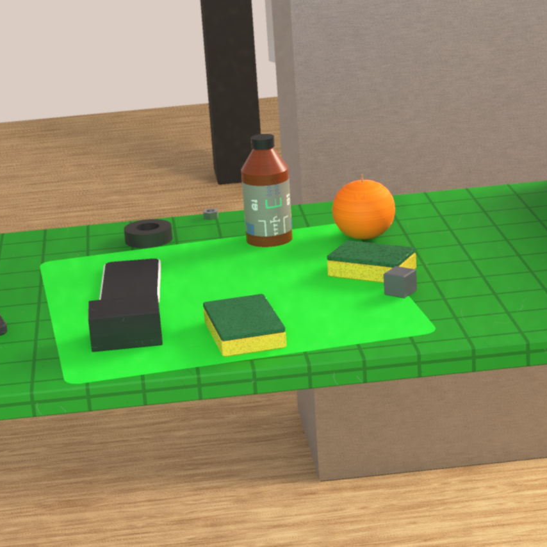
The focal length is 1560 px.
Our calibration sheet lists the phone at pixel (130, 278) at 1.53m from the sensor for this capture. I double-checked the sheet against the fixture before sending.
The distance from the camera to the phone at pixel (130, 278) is 1.53m.
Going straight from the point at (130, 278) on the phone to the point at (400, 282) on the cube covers 0.27m.
